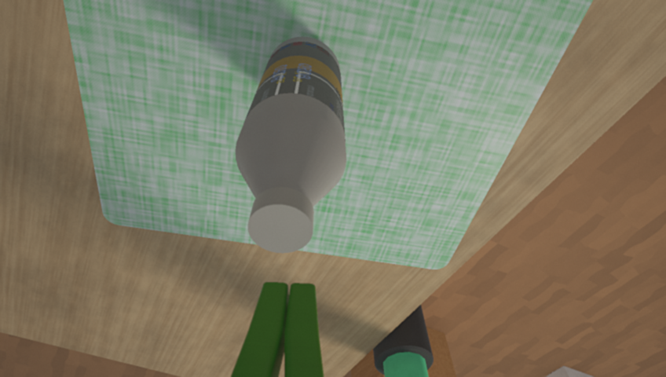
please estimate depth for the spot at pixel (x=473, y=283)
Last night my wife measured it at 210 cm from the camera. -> 210 cm
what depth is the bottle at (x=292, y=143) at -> 24.9 cm
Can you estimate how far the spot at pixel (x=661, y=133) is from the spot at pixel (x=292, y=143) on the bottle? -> 190.4 cm
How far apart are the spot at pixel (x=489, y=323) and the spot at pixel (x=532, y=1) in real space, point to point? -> 229.1 cm
